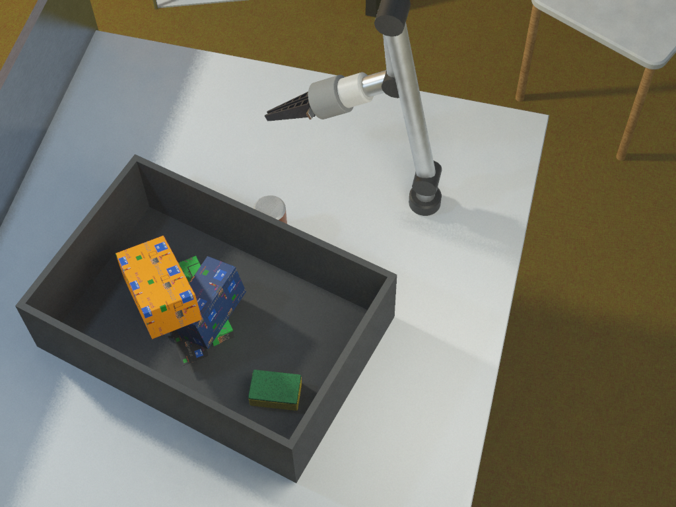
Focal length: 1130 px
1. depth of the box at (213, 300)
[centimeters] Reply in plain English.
The camera is 217cm from the box at (213, 300).
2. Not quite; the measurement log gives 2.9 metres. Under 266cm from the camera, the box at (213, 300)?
No
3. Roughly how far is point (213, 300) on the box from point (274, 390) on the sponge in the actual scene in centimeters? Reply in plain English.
It comes to 28cm.
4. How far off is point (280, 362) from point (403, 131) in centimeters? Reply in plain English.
84cm
